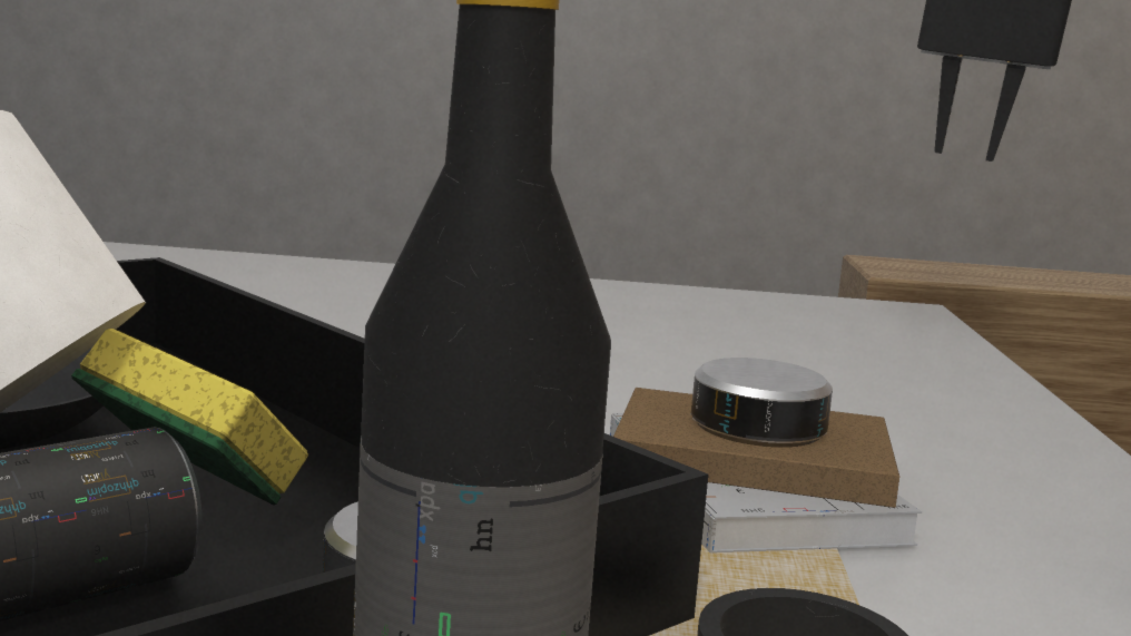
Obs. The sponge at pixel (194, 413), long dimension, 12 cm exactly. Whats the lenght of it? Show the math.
Physical size = 12.0 cm (given)
No estimate is needed, so the answer is 12.0 cm.
